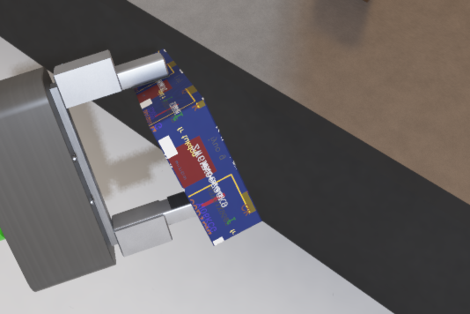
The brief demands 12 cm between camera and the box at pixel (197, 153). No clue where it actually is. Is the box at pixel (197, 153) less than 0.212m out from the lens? No
